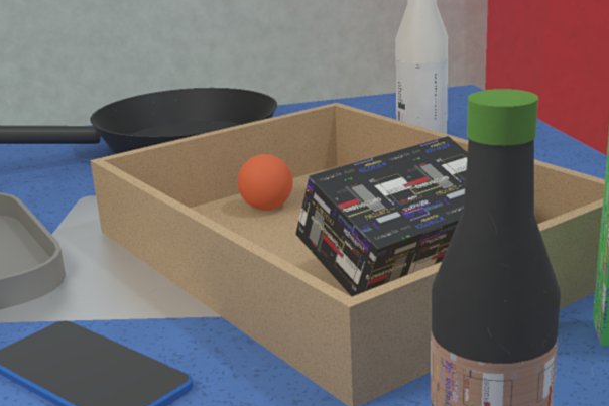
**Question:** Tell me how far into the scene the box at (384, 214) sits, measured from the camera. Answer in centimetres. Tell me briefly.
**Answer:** Close to 67.7 centimeters.

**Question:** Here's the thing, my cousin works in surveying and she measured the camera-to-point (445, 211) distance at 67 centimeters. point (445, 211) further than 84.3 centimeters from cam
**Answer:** Nope.

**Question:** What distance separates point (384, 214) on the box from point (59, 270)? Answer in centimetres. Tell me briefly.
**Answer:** 28.1 centimeters

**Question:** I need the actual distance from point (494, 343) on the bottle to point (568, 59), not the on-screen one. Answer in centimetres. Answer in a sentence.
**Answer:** It comes to 299.9 centimeters.

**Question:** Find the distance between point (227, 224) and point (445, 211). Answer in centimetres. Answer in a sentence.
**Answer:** I get 24.4 centimeters.

